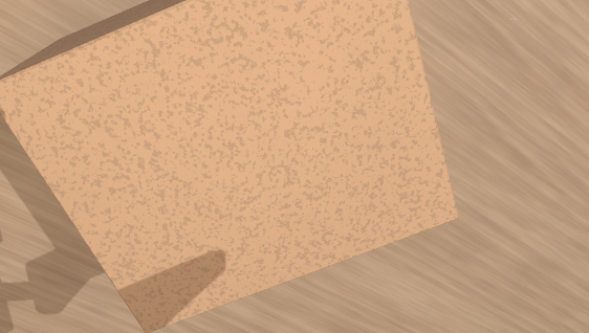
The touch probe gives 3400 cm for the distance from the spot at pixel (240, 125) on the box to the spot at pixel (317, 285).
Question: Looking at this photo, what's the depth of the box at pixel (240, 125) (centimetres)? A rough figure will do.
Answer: That's 16 cm.

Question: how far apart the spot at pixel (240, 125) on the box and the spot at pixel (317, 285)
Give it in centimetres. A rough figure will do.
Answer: Roughly 18 cm. The 3400 cm figure must have the wrong number or unit.

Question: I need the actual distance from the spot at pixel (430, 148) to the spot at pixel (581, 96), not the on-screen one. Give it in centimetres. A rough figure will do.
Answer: 16 cm or so.

